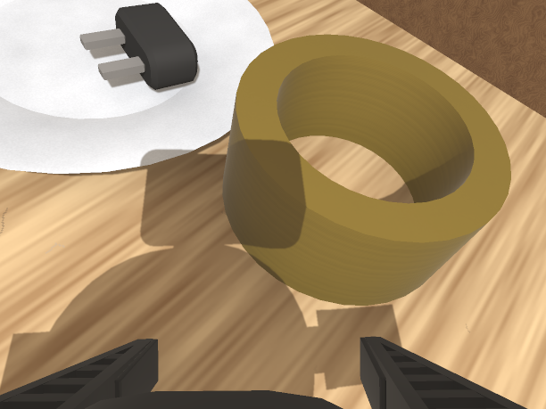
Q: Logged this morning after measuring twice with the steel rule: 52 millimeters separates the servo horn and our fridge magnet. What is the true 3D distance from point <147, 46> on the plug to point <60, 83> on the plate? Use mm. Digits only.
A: 46
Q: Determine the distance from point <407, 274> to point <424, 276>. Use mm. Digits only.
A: 13
